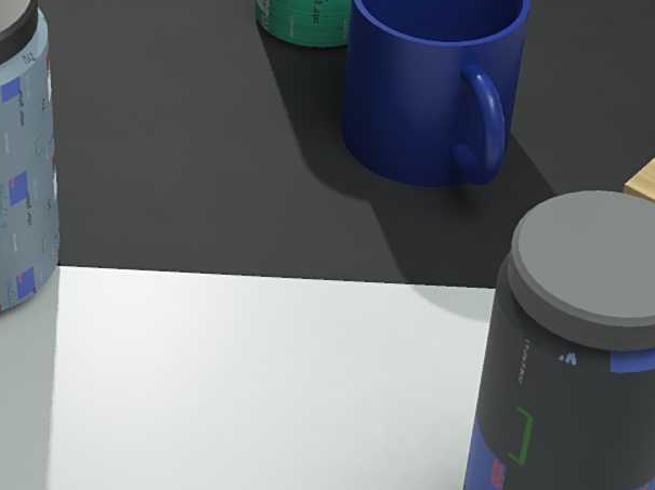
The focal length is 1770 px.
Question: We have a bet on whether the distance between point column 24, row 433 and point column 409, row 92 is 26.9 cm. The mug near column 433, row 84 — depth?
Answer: Approximately 79.8 cm.

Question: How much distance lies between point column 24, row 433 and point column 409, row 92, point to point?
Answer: That's roughly 23.4 cm.

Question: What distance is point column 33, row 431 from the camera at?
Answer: I'd estimate 71.3 cm.

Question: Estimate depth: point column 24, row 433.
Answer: The depth is 71.2 cm.

